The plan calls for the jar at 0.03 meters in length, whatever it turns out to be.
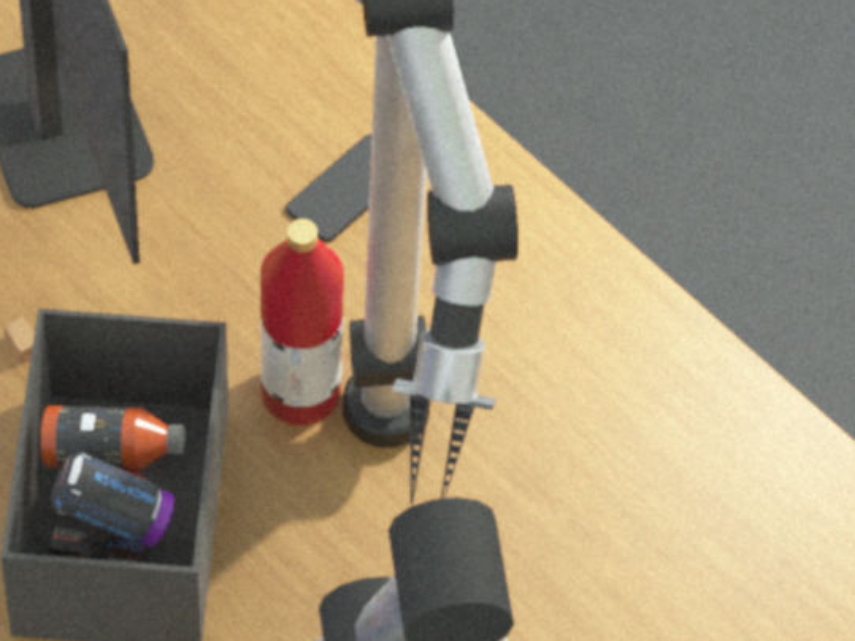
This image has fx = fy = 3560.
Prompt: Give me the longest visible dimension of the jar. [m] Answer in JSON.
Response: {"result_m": 0.12}

